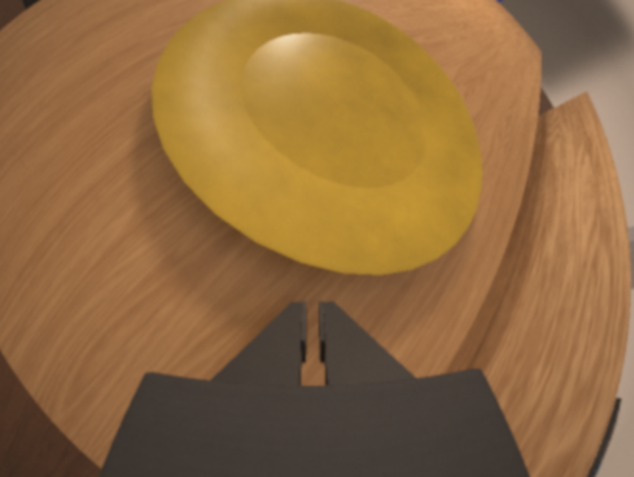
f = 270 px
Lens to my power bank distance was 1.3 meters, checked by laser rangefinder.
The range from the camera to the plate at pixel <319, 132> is 0.167 meters.
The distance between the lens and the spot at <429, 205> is 0.179 meters.
